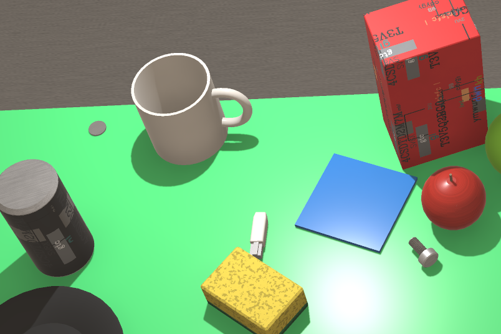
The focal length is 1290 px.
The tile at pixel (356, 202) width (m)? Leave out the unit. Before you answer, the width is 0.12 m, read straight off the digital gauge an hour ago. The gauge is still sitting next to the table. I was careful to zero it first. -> 0.12
